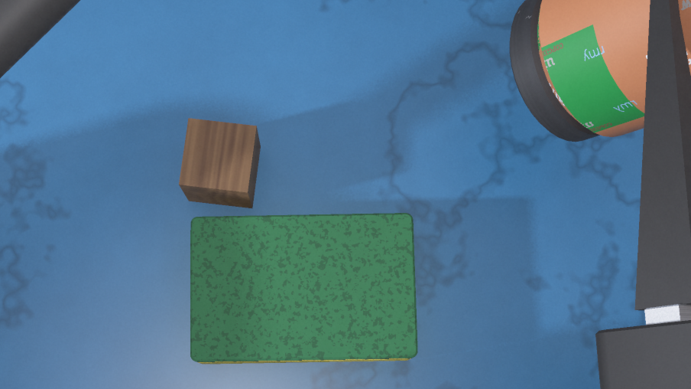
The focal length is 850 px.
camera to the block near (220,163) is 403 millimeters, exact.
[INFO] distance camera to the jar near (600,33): 324 millimeters
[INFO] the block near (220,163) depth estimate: 403 millimeters
